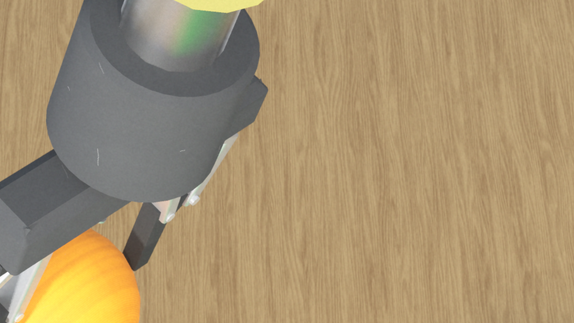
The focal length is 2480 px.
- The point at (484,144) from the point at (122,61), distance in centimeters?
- ~196.1 centimeters
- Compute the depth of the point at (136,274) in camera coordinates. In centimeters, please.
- 266.4 centimeters, roughly.
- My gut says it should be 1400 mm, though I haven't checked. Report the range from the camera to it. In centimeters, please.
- The depth is 266.4 centimeters.
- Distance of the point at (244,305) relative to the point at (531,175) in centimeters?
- Straight line: 38.3 centimeters.
